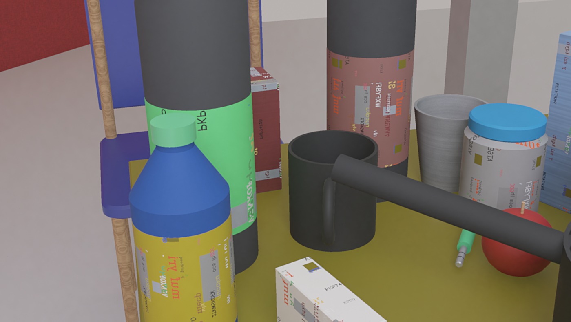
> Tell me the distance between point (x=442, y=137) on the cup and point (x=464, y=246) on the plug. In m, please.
Just about 0.133 m.
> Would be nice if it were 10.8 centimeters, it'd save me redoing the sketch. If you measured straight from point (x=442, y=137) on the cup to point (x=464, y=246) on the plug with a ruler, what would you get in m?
Straight line: 0.133 m.
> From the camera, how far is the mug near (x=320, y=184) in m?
The mug near (x=320, y=184) sits about 0.603 m away.
